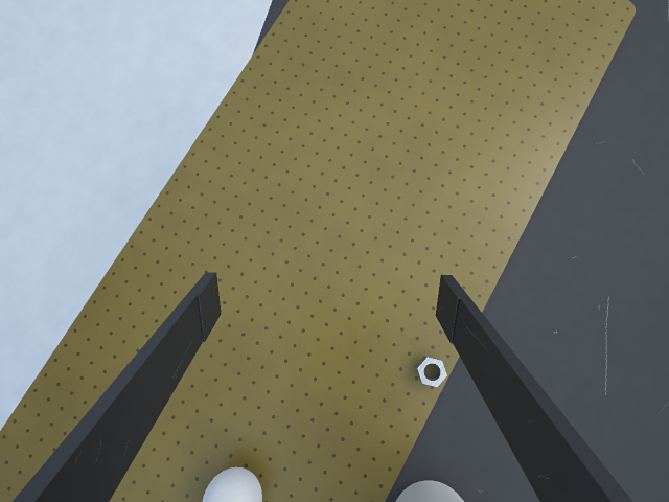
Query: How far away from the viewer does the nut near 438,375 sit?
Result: 21.5cm
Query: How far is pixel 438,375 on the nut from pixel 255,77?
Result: 24.5cm
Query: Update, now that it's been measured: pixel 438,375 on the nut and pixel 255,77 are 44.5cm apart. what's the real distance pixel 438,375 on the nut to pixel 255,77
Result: 44.5cm
